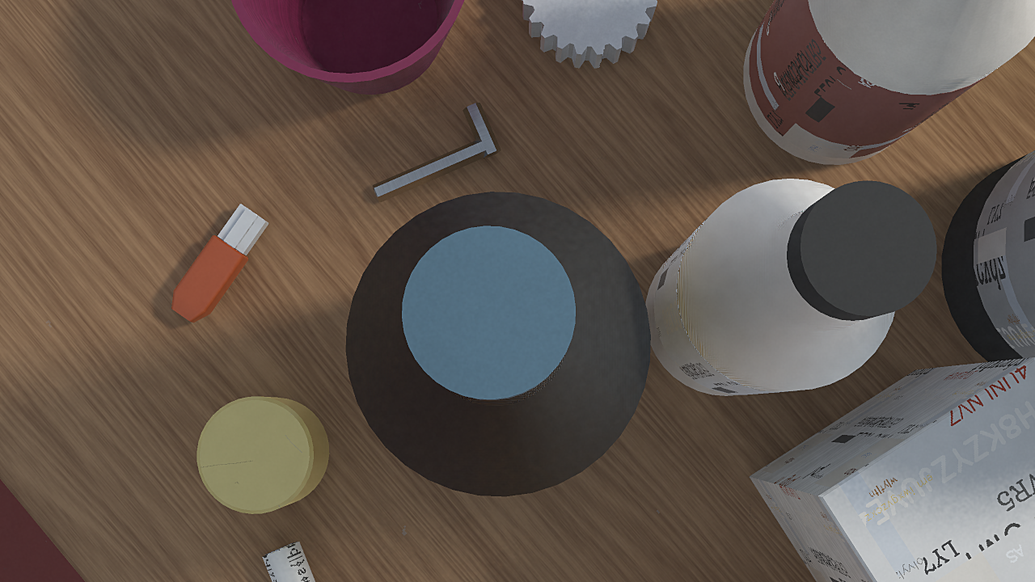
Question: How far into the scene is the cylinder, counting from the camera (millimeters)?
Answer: About 511 mm.

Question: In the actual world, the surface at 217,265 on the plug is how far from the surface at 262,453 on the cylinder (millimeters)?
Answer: About 79 mm.

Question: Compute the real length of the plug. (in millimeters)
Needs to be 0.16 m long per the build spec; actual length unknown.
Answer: About 46 mm.

